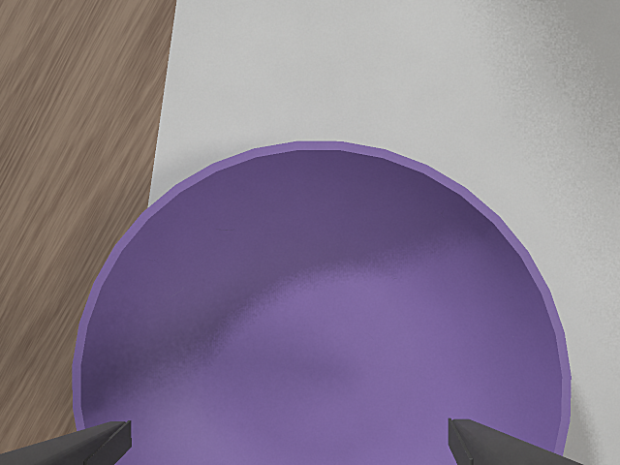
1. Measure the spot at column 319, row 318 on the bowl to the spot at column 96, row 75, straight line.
13.3cm
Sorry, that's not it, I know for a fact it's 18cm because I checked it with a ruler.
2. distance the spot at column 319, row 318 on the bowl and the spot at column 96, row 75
18cm
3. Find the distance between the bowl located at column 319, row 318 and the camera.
28.4cm
